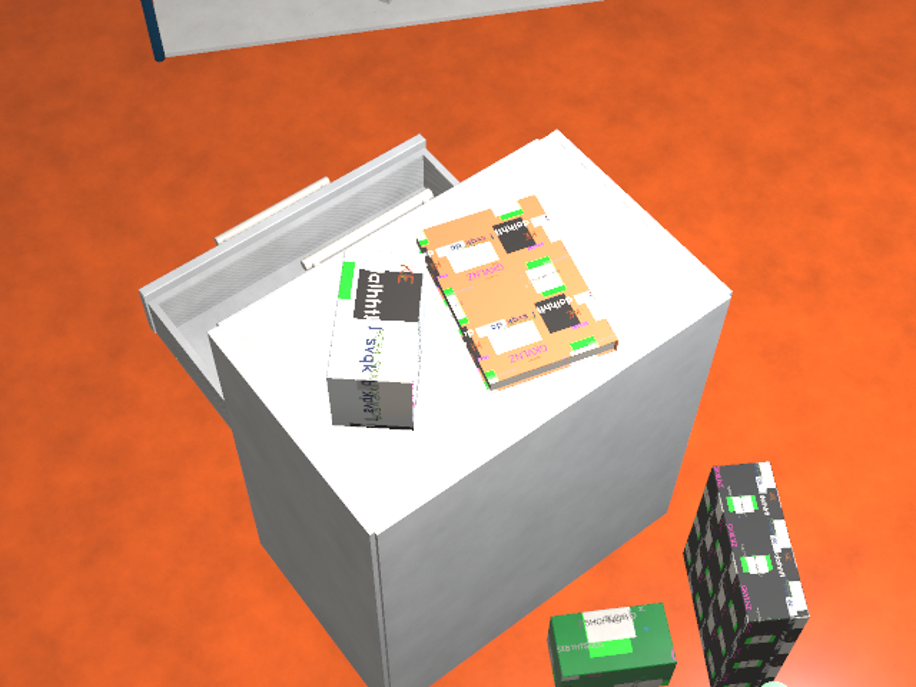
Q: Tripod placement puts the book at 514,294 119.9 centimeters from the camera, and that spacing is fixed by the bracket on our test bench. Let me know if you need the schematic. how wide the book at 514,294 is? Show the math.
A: Depth ≈ 119.9 cm (given)
Edges: (453, 321), (573, 262)
Size in the image = √((573 - 453)² + (321 - 262)²) = 134 px
Focal length ≈ 1360 px
True size = depth · size in the image / focal length = 119.9 · 134 / 1360 = 11.8 cm
